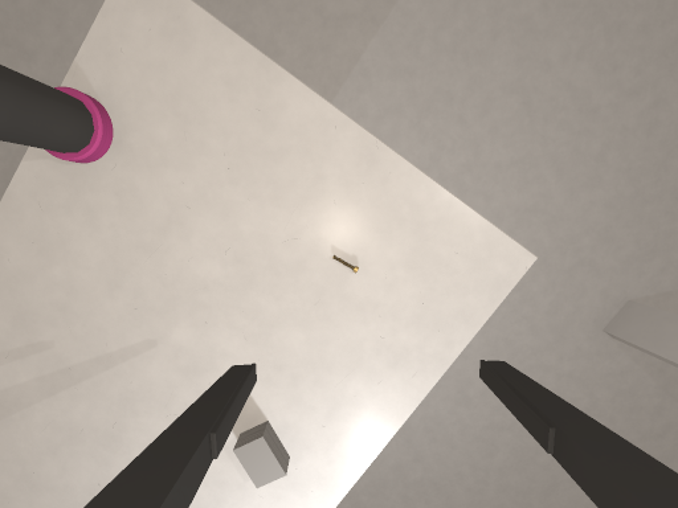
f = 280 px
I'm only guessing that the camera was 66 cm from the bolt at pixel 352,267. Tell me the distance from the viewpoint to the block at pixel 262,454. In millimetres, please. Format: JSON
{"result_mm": 413}
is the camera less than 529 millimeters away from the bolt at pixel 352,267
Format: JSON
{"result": true}
